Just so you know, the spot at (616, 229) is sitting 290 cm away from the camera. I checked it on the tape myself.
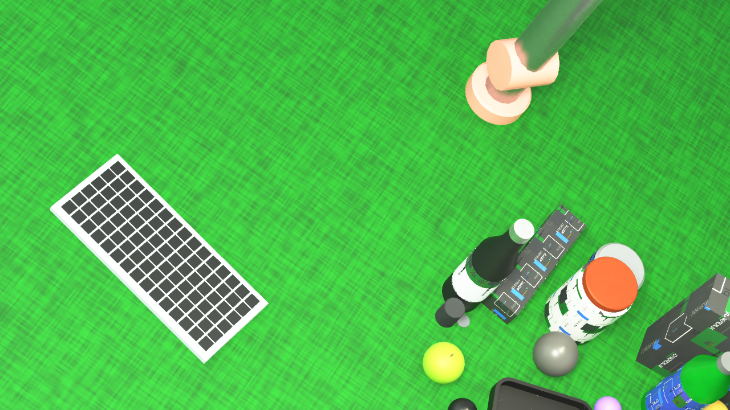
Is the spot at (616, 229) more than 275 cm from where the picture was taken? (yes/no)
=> yes
